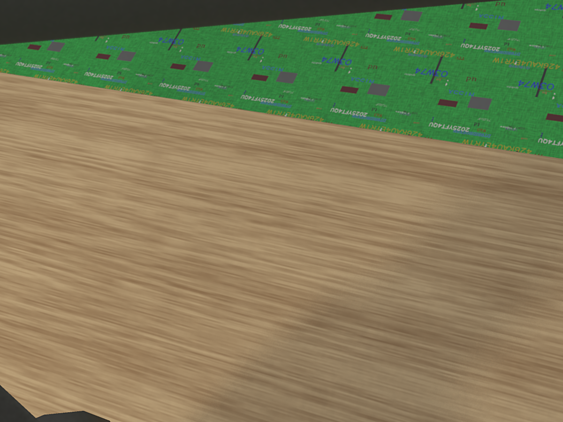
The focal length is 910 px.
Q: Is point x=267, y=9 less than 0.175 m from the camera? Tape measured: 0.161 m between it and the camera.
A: yes
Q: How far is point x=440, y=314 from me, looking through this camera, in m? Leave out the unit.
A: 0.473
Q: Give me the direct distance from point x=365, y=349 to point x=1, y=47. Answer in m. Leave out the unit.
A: 1.535
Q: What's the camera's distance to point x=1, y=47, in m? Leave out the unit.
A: 1.827
